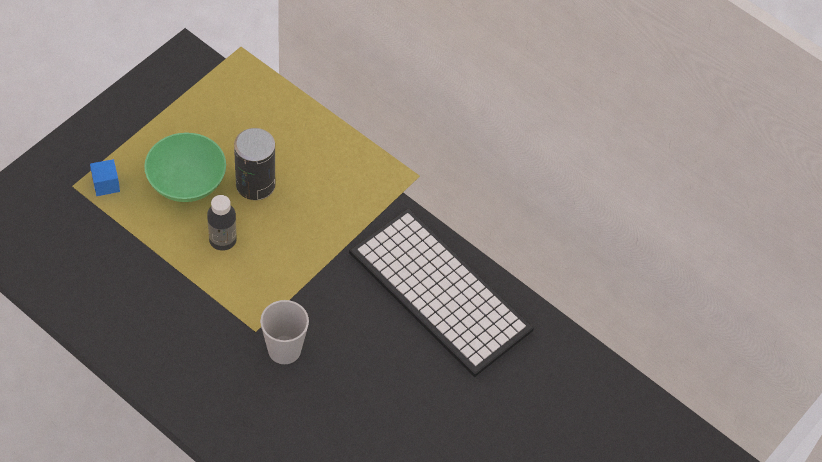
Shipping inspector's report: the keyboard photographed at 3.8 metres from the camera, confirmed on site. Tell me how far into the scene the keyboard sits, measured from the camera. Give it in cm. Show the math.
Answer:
Distance ≈ 380.0 cm, as given
So the depth is 380.0 cm.
